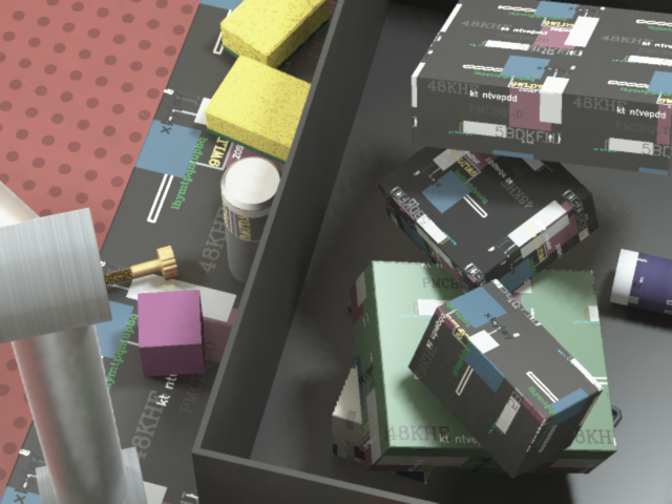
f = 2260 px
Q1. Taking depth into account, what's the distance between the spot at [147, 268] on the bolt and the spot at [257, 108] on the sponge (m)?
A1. 0.18 meters.

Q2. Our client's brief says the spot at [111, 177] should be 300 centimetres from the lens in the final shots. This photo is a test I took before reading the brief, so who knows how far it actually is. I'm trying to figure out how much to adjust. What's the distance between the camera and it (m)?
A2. 2.88 meters.

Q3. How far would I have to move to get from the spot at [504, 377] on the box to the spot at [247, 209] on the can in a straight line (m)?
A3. 0.3 meters.

